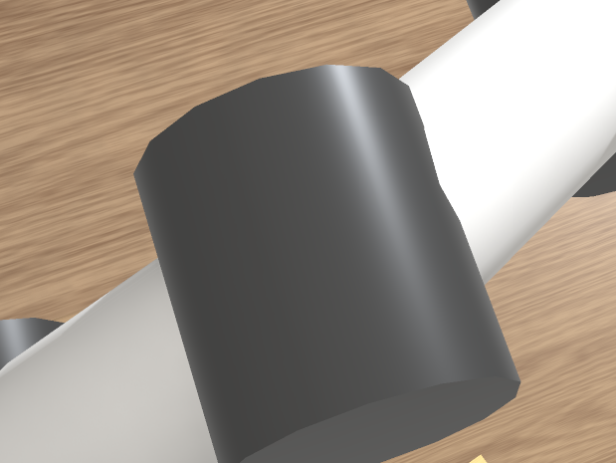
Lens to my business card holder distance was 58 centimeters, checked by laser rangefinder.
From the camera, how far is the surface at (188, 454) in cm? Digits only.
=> 45.1
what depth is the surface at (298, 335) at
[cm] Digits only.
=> 38.5
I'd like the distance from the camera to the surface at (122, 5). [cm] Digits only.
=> 177.2
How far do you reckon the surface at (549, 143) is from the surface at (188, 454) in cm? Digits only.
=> 16.5
